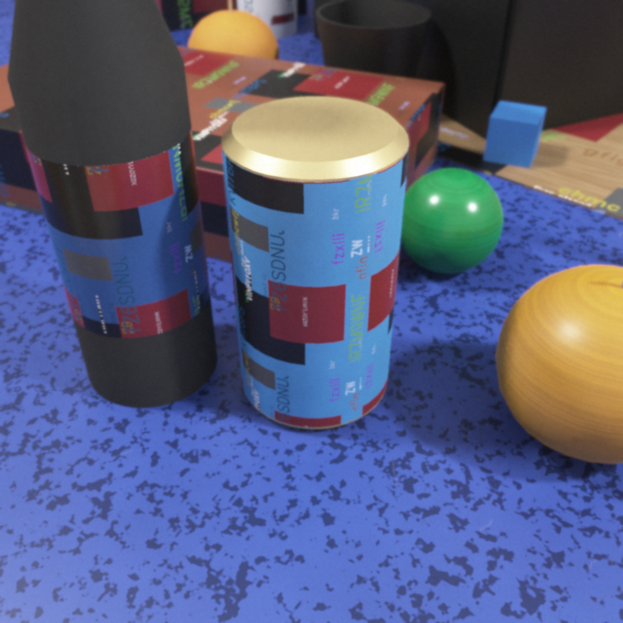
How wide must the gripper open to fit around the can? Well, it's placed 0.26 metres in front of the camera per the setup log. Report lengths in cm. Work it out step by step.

Depth ≈ 26.0 cm (given)
Opposite edges: (231, 254), (397, 269)
Span in the image = √((397 − 231)² + (269 − 254)²) = 167 px
Focal length ≈ 680 px
Actual span = depth × span in the image / focal length = 26.0 × 167 / 680 = 6.4 cm
